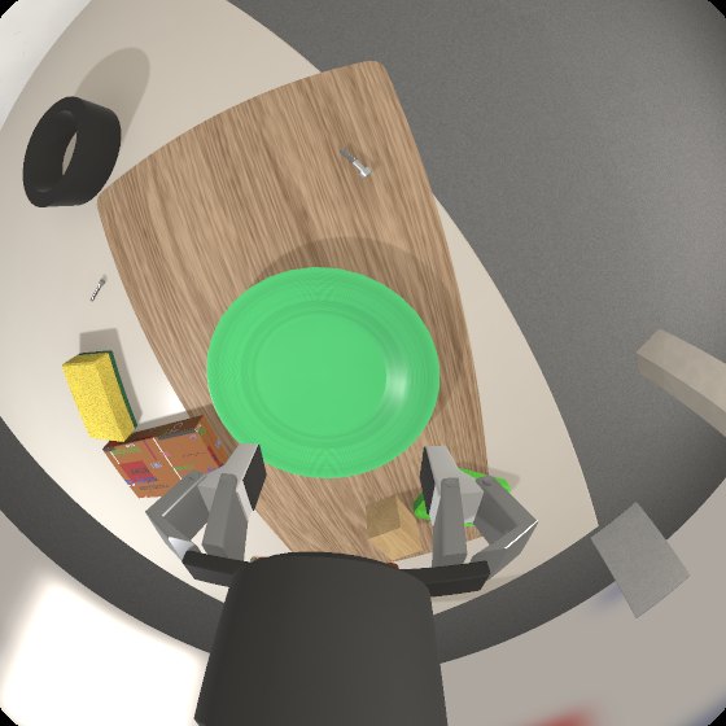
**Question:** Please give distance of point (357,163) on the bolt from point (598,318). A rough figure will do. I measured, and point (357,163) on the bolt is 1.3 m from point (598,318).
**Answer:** 1.3 m

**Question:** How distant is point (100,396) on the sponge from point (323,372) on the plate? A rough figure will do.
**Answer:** about 0.27 m

